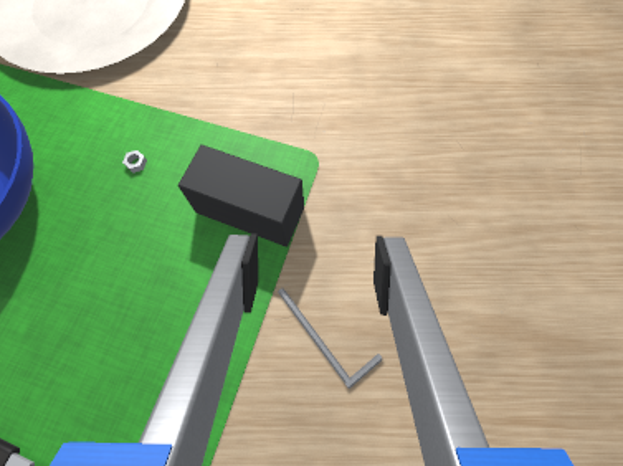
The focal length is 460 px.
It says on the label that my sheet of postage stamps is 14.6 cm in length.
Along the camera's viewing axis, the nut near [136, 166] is 38.9 cm out.
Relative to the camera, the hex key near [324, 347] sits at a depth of 34.4 cm.
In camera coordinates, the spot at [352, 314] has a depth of 35.6 cm.
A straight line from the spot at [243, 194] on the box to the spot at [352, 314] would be 12.3 cm long.
